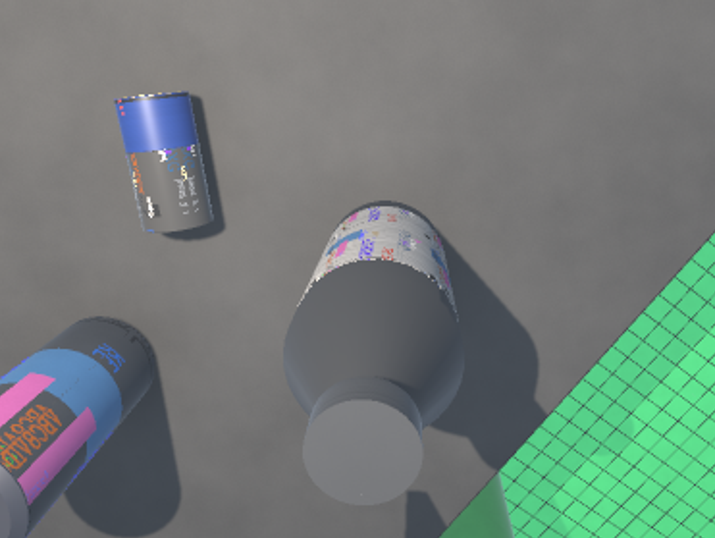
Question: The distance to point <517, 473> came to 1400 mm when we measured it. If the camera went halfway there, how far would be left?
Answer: 700 mm

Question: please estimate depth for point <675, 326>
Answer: 1285 mm

